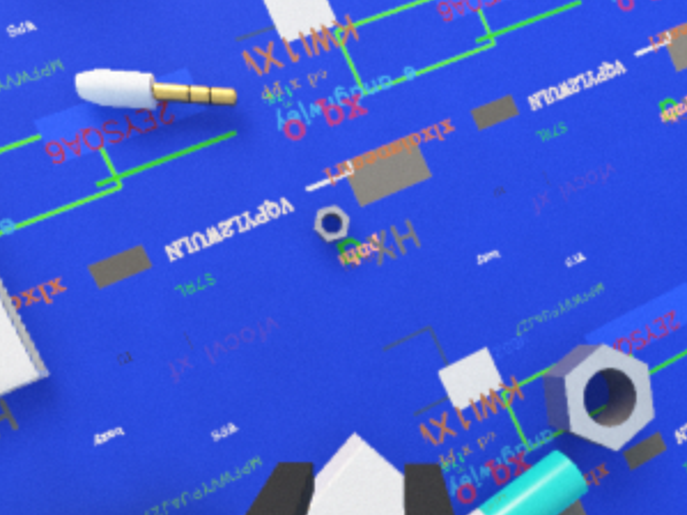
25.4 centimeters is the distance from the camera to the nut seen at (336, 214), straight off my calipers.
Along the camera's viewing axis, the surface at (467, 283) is 26 centimeters out.
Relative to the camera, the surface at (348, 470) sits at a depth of 21 centimeters.
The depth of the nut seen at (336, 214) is 25.4 centimeters.
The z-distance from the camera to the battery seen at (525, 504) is 22.2 centimeters.
